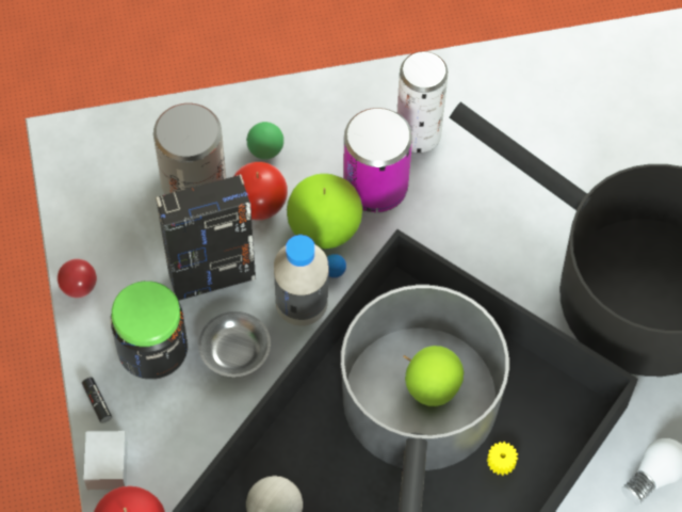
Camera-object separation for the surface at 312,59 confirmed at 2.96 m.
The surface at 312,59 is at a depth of 2.96 m.
